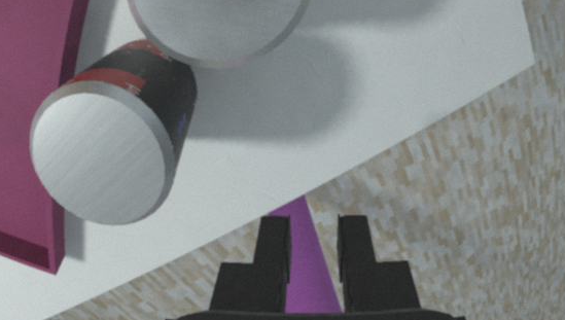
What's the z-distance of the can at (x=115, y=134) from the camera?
14.5 centimeters

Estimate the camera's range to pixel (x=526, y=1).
84.4 centimeters

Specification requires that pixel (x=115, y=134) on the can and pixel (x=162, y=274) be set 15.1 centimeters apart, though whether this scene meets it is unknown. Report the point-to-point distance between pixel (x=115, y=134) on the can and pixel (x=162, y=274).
113.2 centimeters

